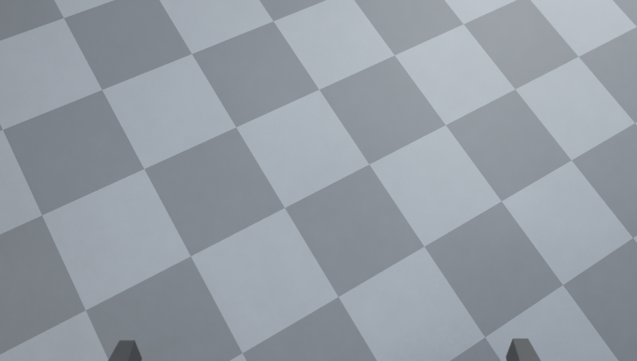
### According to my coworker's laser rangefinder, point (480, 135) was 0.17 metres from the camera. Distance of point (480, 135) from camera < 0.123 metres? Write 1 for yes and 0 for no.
0

